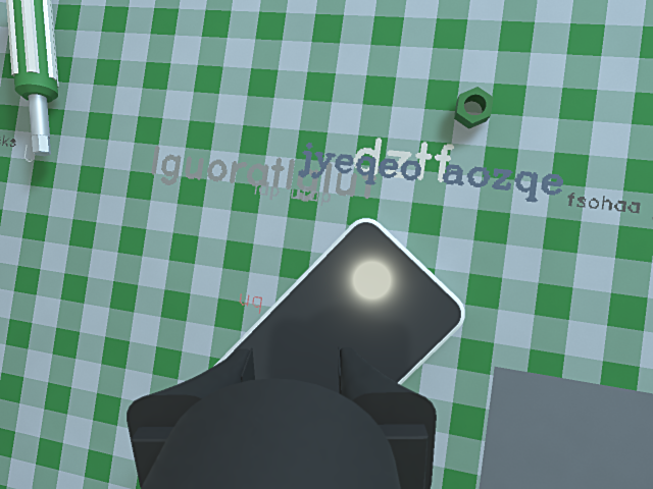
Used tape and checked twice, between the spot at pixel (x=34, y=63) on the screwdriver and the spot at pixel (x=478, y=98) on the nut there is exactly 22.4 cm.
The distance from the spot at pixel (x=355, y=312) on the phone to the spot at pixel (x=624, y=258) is 12.1 cm.
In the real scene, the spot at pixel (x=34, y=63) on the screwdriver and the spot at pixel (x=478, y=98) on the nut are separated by 22.4 cm, point to point.
